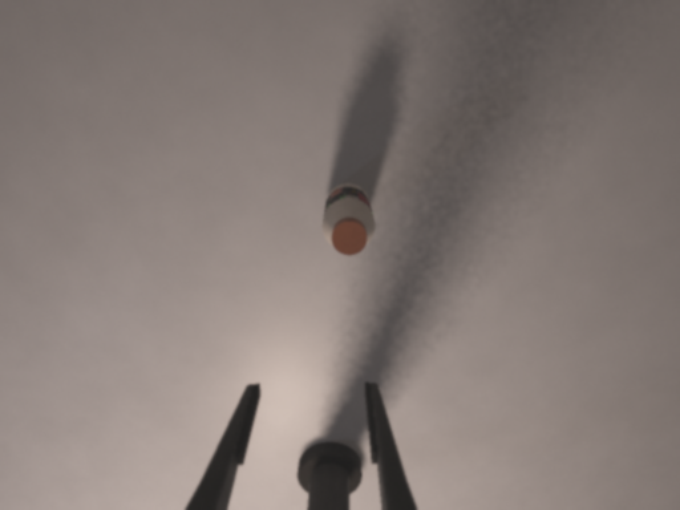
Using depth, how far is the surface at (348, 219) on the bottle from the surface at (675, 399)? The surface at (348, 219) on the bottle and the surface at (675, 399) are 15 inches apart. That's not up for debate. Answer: 15 inches
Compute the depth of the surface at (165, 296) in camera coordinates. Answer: 13.9 inches
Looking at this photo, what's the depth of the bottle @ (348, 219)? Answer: 9.8 inches
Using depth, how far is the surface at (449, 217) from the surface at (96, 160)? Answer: 10.9 inches
